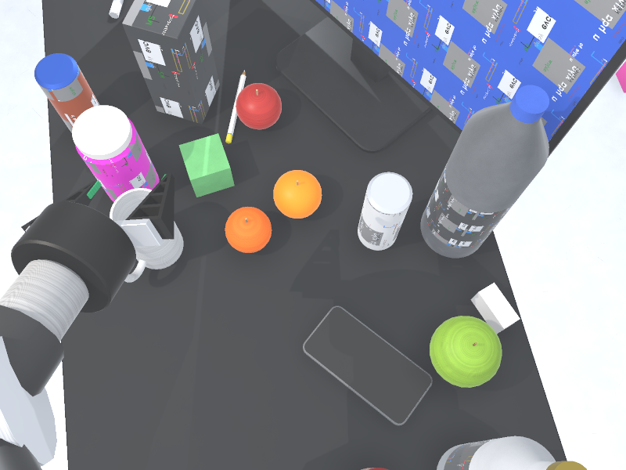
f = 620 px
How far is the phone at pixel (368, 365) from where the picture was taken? 76.6 cm
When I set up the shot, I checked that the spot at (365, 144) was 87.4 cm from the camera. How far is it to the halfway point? 43.7 cm
